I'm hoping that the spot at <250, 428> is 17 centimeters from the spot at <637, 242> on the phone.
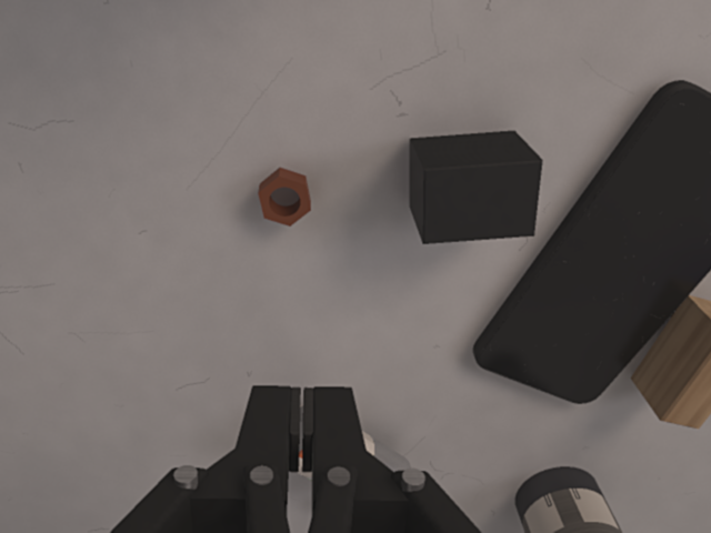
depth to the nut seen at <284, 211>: 26 centimeters
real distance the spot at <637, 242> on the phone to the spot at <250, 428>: 20 centimeters
